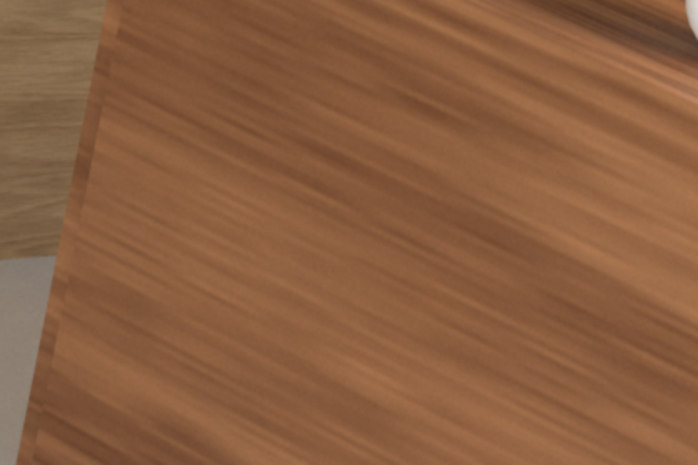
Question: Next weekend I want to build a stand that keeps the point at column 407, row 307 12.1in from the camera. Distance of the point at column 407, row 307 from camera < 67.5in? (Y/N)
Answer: Y

